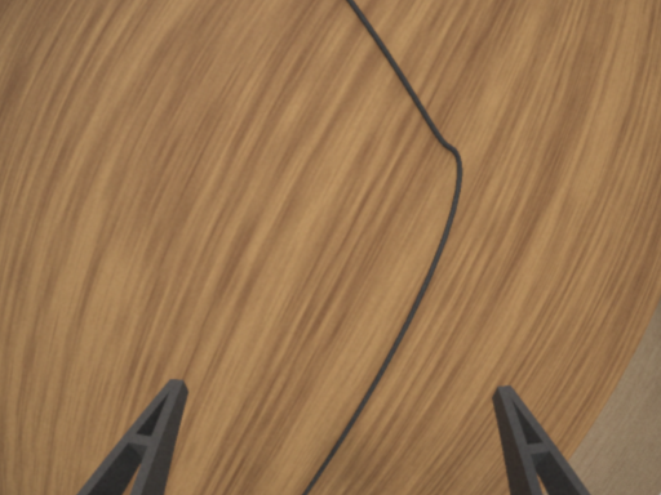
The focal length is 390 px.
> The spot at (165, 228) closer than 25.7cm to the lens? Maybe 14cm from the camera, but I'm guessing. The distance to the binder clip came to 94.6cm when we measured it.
yes
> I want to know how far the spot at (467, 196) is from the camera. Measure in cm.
21.6
